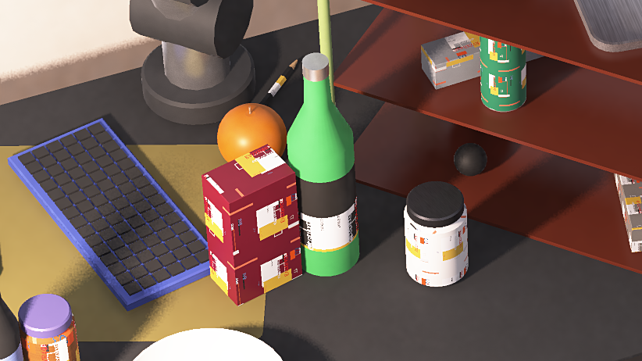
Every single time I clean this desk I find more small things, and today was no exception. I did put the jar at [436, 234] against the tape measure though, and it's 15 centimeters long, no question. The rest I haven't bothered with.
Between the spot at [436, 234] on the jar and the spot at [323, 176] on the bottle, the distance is 18 centimeters.
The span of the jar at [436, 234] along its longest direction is 15 centimeters.
